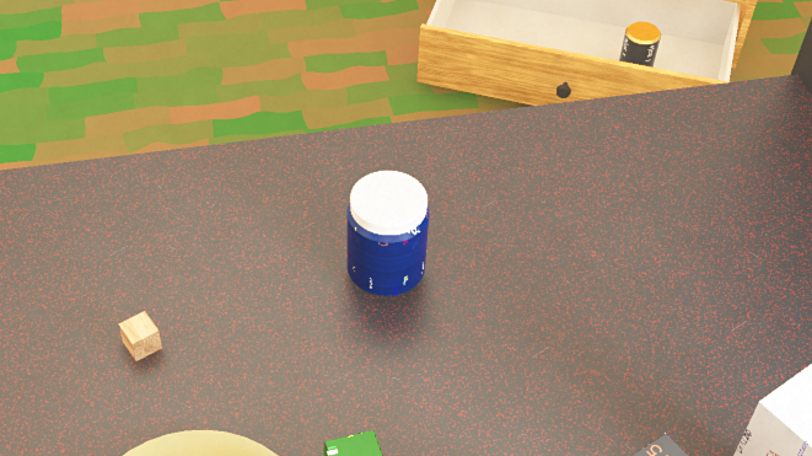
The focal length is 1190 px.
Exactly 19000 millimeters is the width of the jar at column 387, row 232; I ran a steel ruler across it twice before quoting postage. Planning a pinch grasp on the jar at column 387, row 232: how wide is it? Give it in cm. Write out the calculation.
19000 millimeters can't be right, so I'll go by the picture.
Depth ≈ 107.2 cm
Edge pixels: (347, 233), (426, 233)
Apparent size = 426 - 347 = 79 px
True size = depth × apparent size / focal length = 107.2 × 79 / 1190 = 7.1 cm
